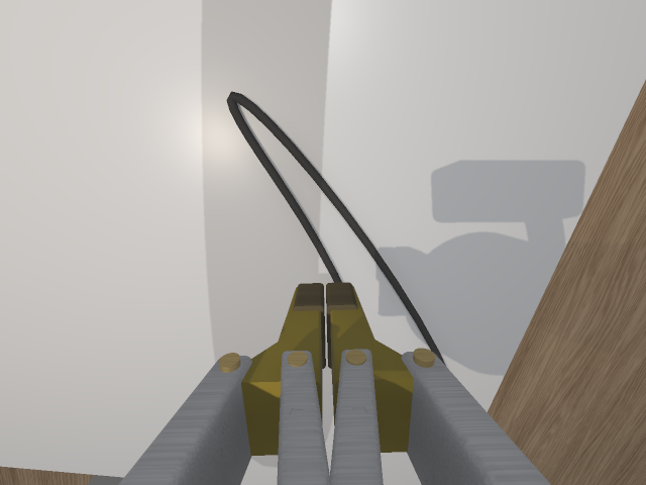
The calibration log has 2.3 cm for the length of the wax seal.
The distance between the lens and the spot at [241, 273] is 22.3 cm.
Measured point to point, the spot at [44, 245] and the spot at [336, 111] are 24.3 cm apart.
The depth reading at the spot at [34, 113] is 18.4 cm.
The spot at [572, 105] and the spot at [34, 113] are 37.4 cm apart.
